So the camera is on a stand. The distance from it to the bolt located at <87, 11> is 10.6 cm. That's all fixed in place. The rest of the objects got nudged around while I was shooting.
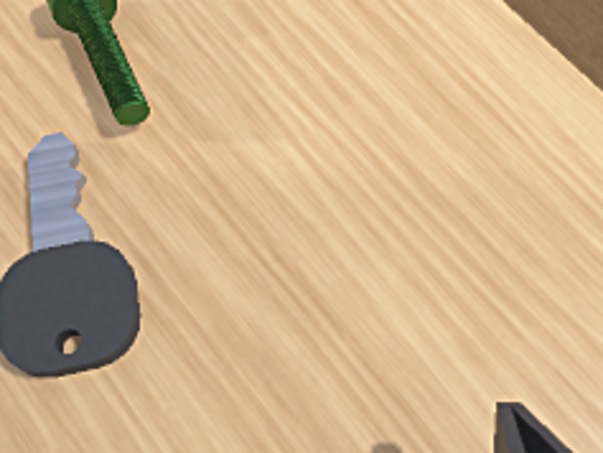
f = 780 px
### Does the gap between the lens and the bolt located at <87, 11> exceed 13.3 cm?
no

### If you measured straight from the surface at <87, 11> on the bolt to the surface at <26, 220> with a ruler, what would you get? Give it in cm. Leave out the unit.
2.8

